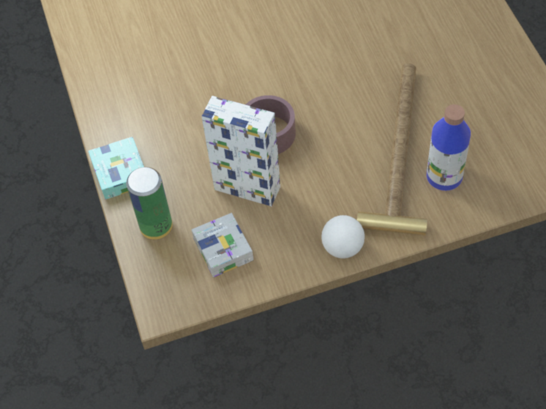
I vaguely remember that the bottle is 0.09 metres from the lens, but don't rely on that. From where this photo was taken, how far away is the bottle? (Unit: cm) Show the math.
Real size ≈ 5.8 cm
Opposite edges: (430, 144), (467, 150)
Size in pixels = √((467 - 430)² + (150 - 144)²) = 37 px
Focal length ≈ 1030 px
Depth = focal length × real size / size in pixels = 1030 × 5.8 / 37 = 161.5 cm
